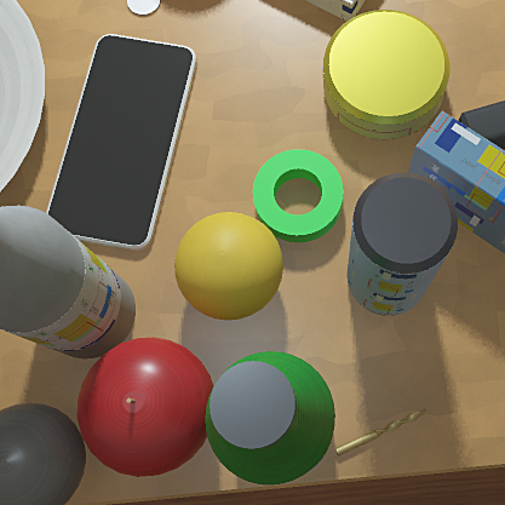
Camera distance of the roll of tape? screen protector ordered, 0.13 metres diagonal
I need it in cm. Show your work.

Physical size ≈ 5.8 cm
Opposite edges: (253, 195), (342, 195)
Size in pixels = 342 − 253 = 89 px
Focal length ≈ 810 px
Depth = focal length × physical size ÷ size in pixels = 810 × 5.8 ÷ 89 = 52.8 cm
